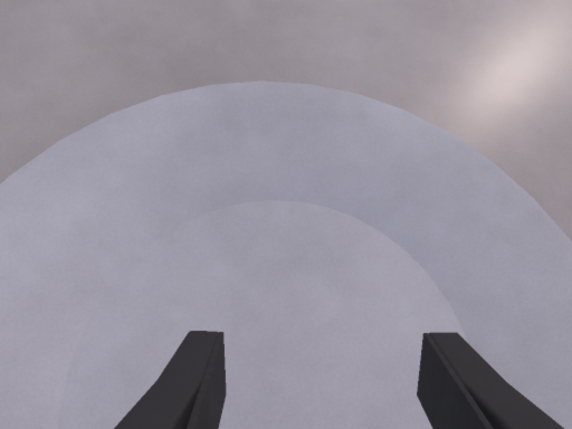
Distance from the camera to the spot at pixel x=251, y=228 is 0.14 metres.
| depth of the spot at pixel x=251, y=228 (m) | 0.14 |
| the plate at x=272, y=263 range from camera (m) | 0.135 |
